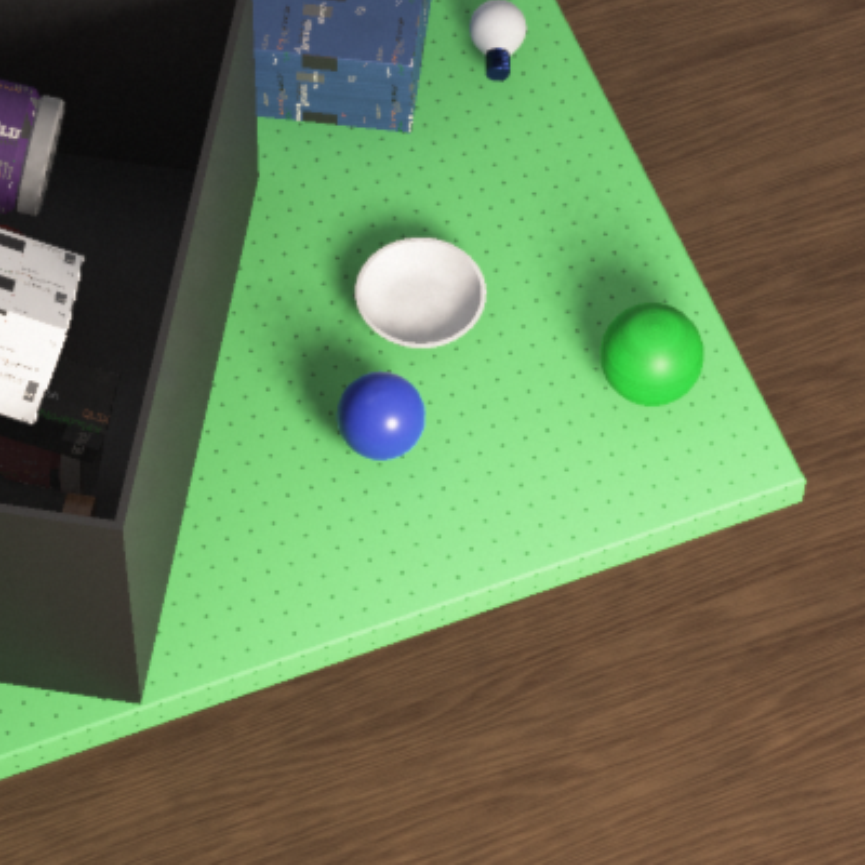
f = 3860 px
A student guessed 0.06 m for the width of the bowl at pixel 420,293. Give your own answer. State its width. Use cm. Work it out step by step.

Depth ~ 252.0 cm
Edges: (355, 293), (485, 293)
Size in the image = 485 - 355 = 130 px
Real size = depth * size in the image / focal length = 252.0 * 130 / 3860 = 8.5 cm
